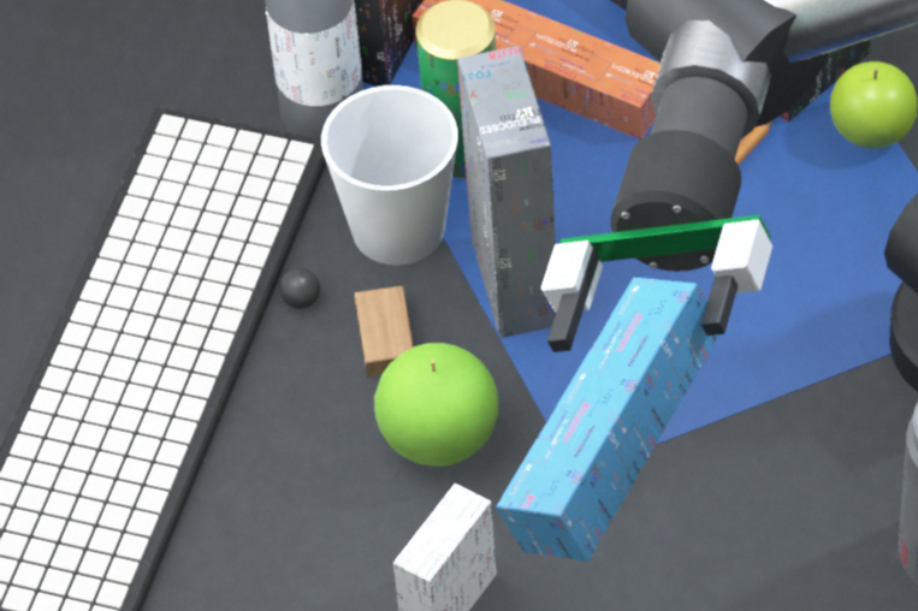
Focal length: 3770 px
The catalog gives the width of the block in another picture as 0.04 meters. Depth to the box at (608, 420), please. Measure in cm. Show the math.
Physical size ≈ 6.0 cm
Endpoints: (565, 391), (655, 444)
Size in the image = √((655 − 565)² + (444 − 391)²) = 104 px
Depth = focal length × physical size ÷ size in the image = 3770 × 6.0 ÷ 104 = 217.5 cm
